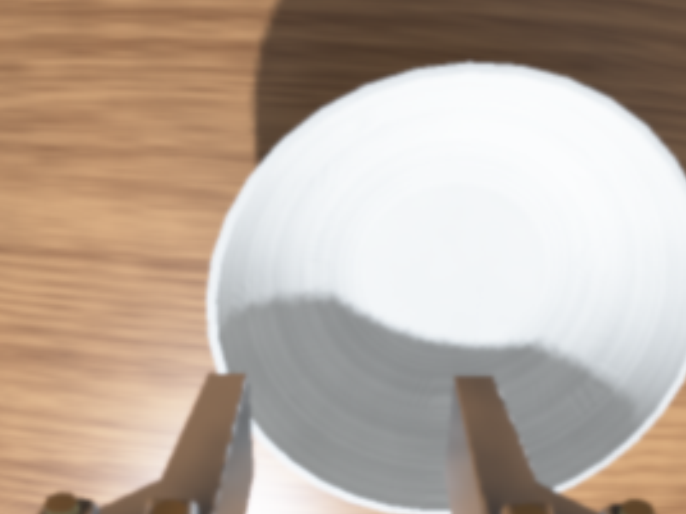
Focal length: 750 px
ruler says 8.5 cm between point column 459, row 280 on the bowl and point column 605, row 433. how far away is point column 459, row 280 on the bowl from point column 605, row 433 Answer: 8.5 cm
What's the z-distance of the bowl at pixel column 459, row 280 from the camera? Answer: Roughly 28.8 cm
